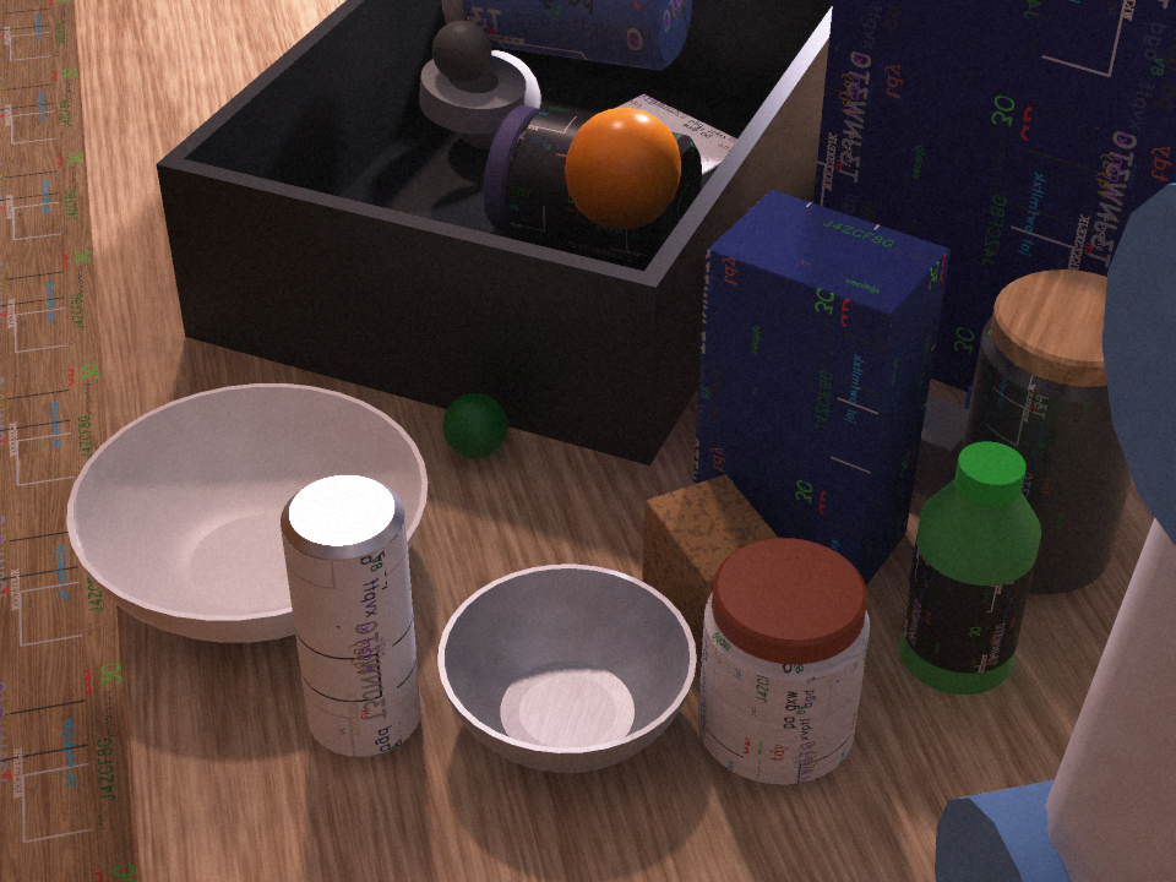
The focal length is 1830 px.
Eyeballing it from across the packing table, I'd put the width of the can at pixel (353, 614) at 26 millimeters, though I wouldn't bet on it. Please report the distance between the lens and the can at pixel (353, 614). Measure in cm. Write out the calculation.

Physical span ~ 5.2 cm
Endpoints: (294, 621), (412, 610)
Span in the image = sqrt((412 - 294)**2 + (621 - 610)**2) = 119 px
Depth = focal length * physical span / span in the image = 1830 * 5.2 / 119 = 80.0 cm
